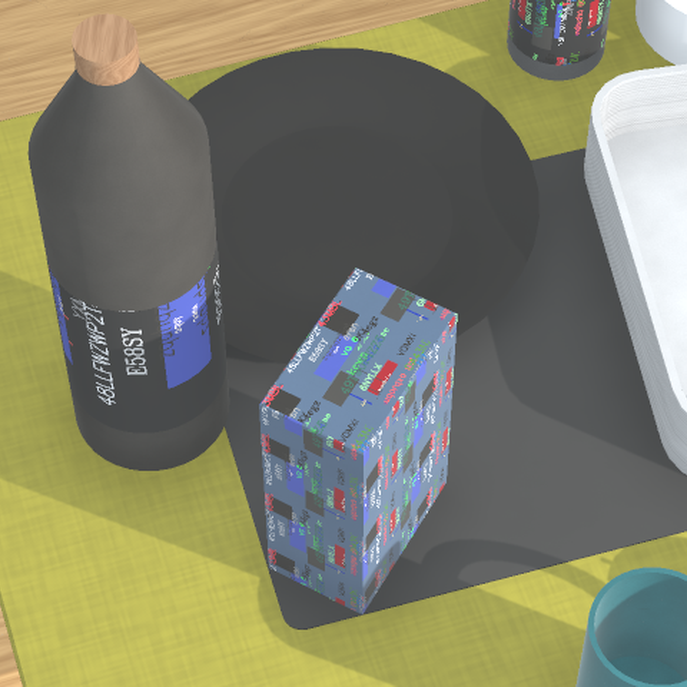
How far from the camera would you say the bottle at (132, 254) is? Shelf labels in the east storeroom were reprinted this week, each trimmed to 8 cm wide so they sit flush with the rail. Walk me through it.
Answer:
Real size ≈ 8.4 cm
Edge pixels: (46, 249), (214, 235)
Size in the image = √((214 − 46)² + (249 − 235)²) = 169 px
Focal length ≈ 2330 px
Distance from the camera = focal length × real size ÷ size in the image = 2330 × 8.4 ÷ 169 = 115.8 cm
